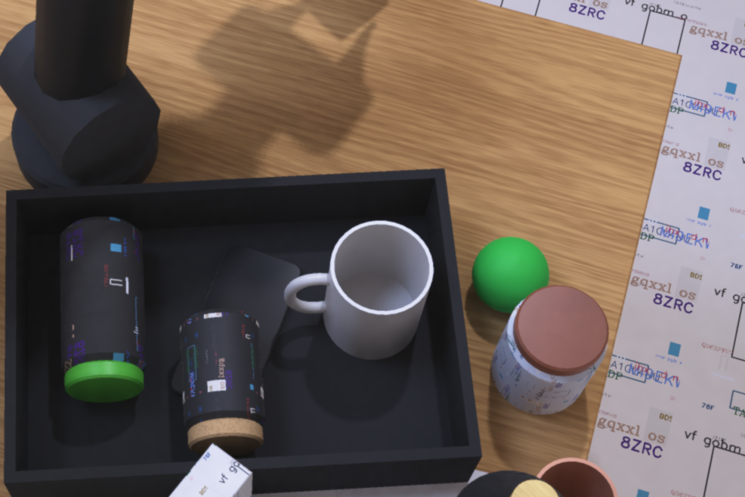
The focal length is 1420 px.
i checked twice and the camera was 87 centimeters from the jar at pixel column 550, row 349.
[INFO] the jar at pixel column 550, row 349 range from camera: 87 centimeters
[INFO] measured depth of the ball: 92.6 centimeters
